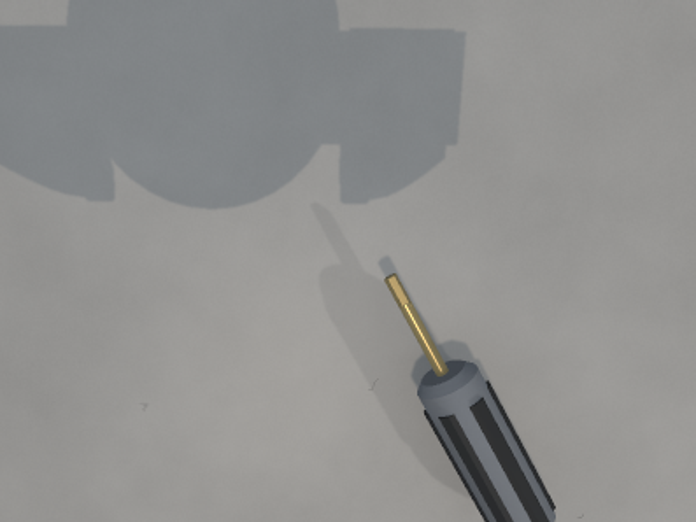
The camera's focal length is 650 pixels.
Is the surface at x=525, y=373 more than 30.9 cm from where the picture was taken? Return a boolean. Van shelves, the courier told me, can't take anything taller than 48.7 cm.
False
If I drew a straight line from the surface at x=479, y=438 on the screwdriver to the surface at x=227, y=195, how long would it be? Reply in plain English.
Looks like 11.1 cm.
